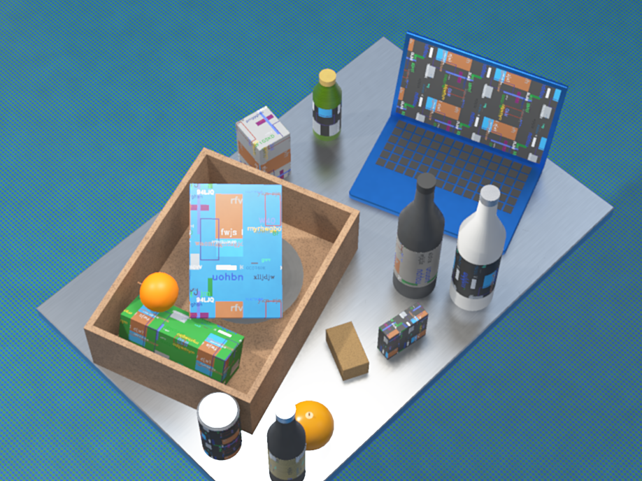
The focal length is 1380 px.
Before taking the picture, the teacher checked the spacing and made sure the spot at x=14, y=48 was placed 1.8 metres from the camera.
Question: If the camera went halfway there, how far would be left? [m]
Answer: 0.9

